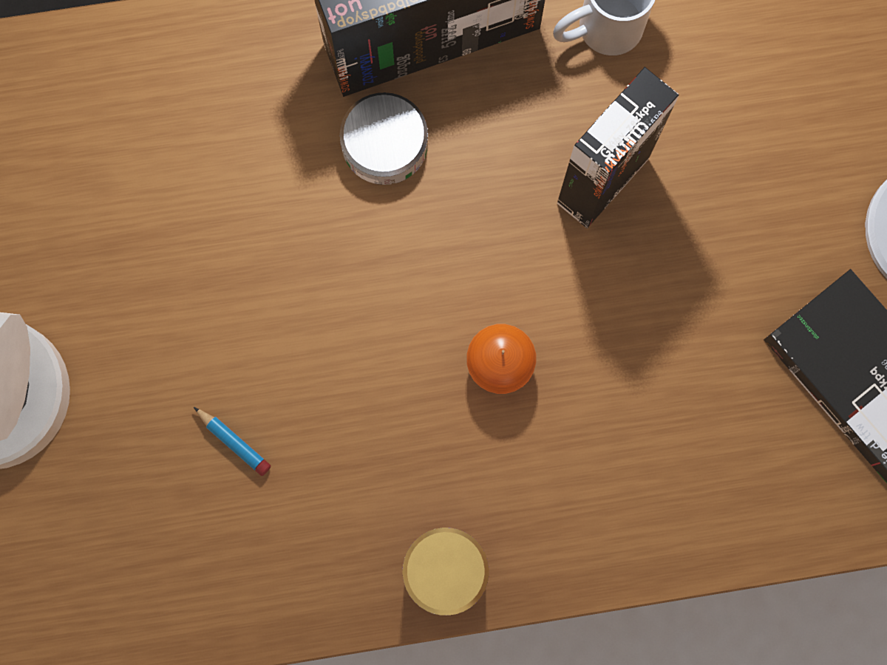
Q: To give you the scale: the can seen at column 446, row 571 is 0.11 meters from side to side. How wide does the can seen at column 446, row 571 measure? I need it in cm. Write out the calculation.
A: Physical span ≈ 11.0 cm (your figure)
Answer: 11.0 cm
